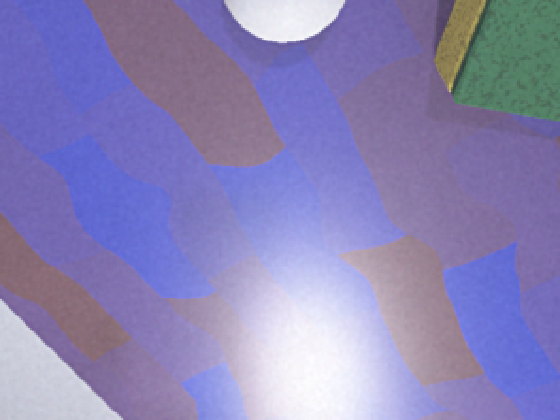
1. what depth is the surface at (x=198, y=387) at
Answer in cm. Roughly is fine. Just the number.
39
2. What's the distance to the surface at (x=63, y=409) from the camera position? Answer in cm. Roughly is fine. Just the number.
152
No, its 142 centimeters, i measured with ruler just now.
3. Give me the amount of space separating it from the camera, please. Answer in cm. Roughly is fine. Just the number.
142
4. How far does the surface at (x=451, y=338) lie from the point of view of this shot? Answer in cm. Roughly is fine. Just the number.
35
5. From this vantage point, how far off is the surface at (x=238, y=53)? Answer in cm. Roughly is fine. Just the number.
26
